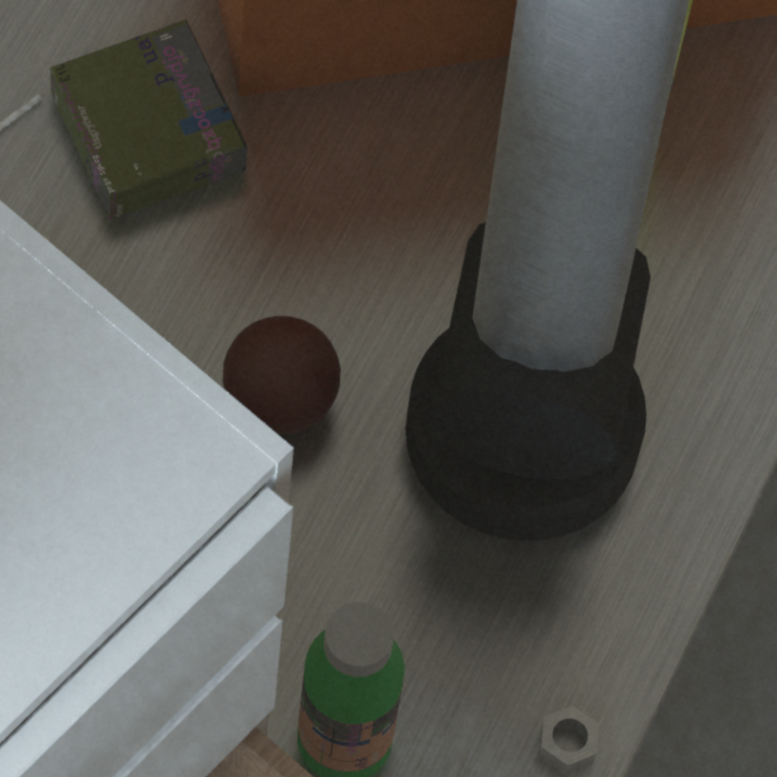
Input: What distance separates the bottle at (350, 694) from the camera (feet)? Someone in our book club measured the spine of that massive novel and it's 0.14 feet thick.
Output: approx. 5.7 feet
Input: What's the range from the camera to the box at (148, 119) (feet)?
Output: approx. 6.4 feet
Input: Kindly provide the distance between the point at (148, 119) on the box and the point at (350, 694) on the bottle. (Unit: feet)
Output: approx. 1.2 feet
